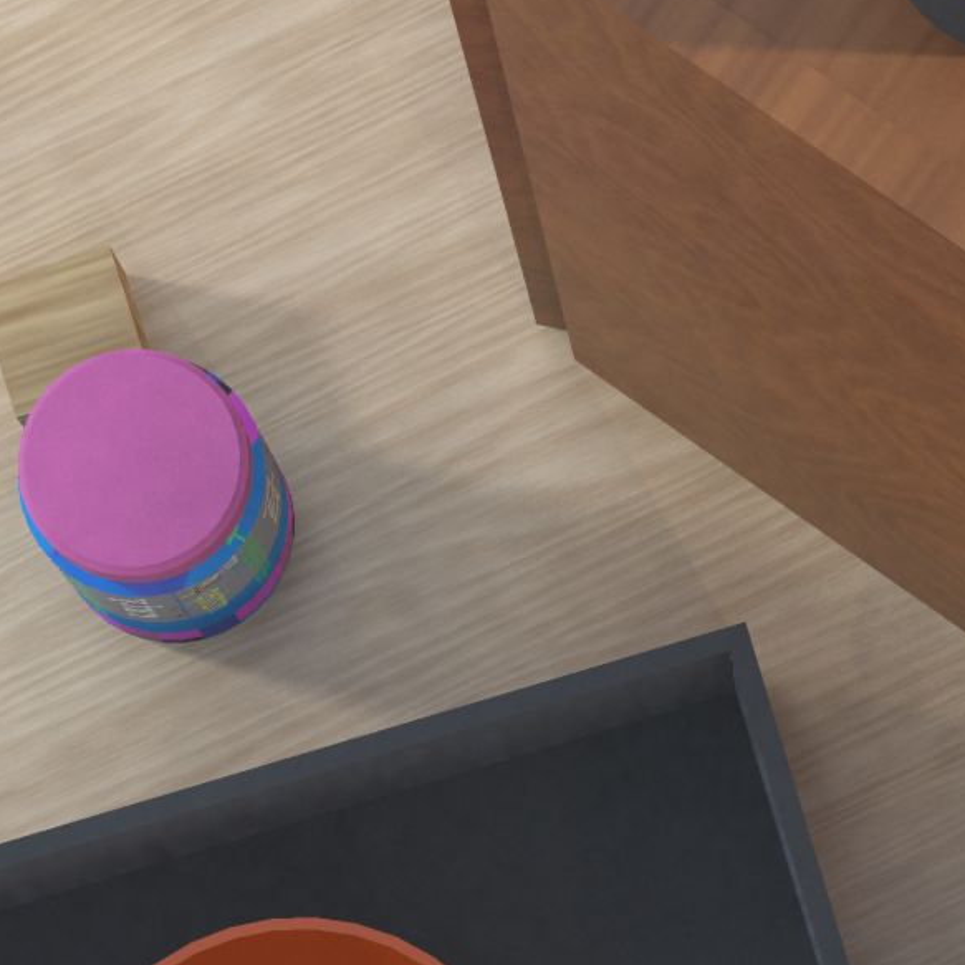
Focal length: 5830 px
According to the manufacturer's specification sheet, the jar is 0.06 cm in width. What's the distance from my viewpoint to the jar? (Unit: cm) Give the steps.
0.06 cm can't be right, so I'll go by the picture.
True size ≈ 6.4 cm
Opposite edges: (61, 573), (251, 417)
Size in pixels = √((251 − 61)² + (573 − 417)²) = 246 px
Depth = focal length × true size / size in pixels = 5830 × 6.4 / 246 = 151.7 cm
